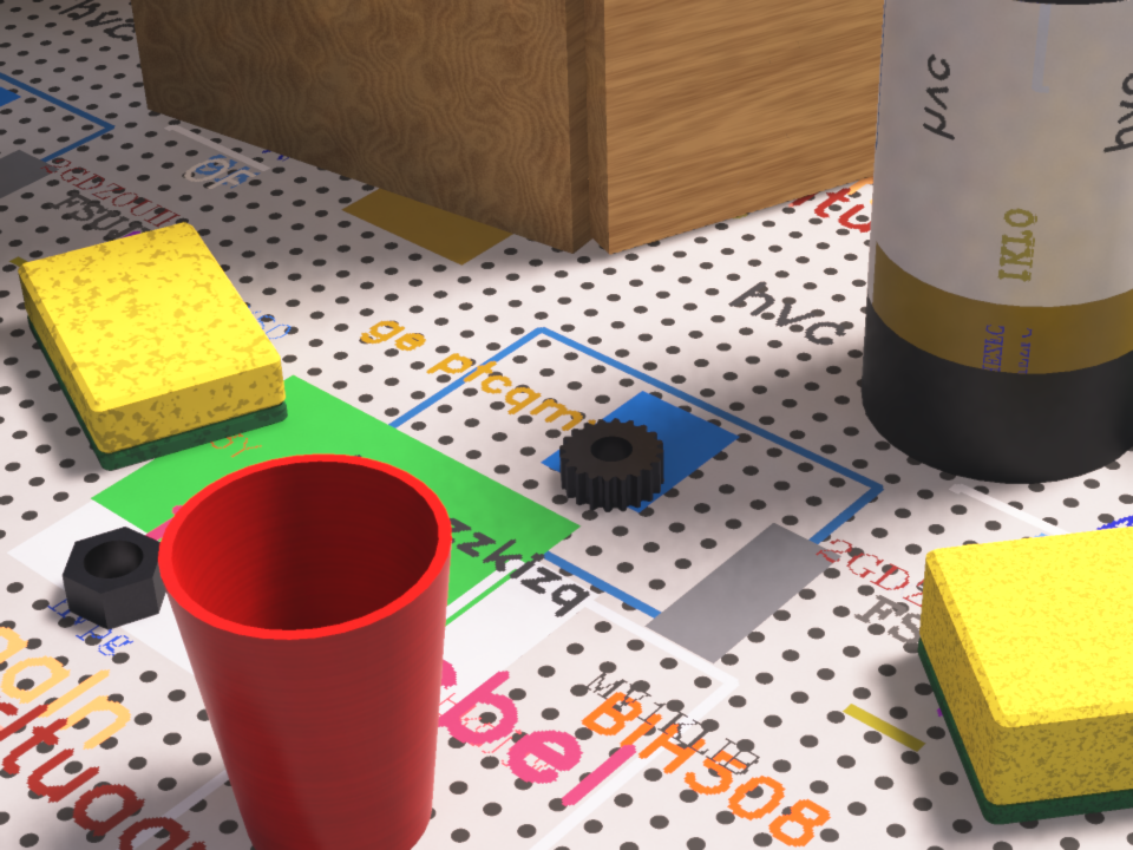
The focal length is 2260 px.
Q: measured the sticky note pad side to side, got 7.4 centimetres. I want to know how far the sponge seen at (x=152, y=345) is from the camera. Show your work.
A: Real span: about 6.6 cm
Endpoints: (52, 371), (250, 314)
Span in pixels = sqrt((250 - 52)^2 + (371 - 314)^2) = 206 px
Depth = focal length * real span / span in pixels = 2260 * 6.6 / 206 = 72.4 cm
